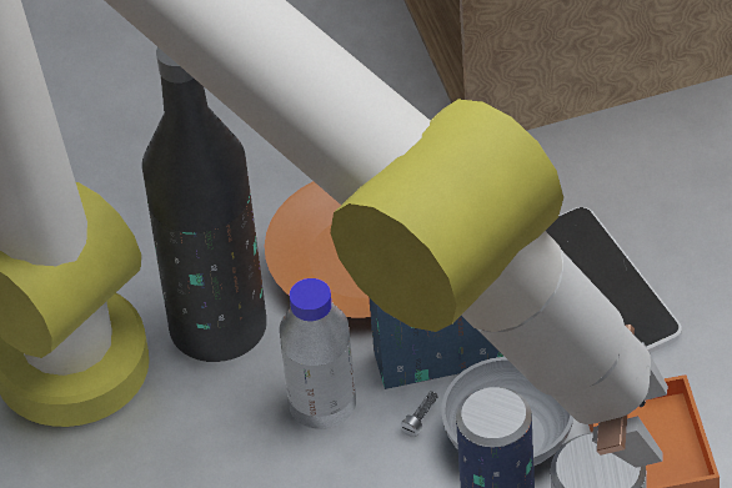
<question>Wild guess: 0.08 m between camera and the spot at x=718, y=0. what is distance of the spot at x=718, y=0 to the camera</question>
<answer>approx. 2.62 m</answer>
